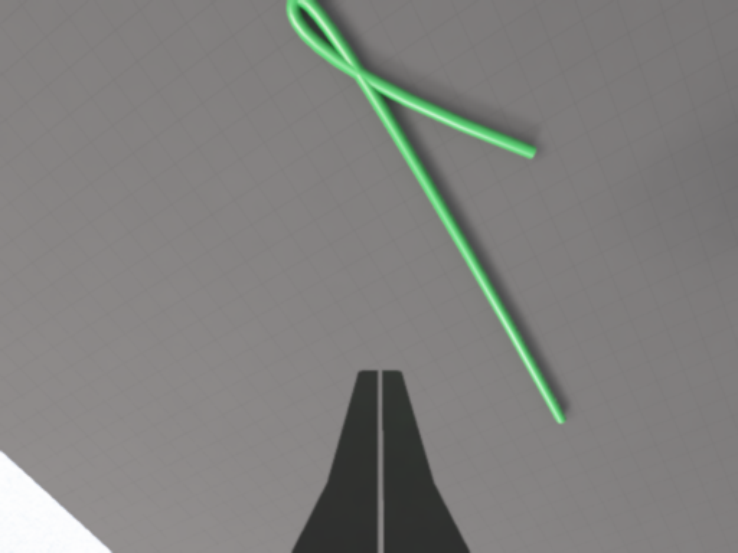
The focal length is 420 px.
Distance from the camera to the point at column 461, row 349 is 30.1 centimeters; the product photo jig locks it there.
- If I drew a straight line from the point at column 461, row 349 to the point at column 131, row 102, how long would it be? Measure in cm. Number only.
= 26.4
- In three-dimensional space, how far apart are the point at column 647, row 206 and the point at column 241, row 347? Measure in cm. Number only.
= 28.5
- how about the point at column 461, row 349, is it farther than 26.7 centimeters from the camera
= yes
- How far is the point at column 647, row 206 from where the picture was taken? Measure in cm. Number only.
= 26
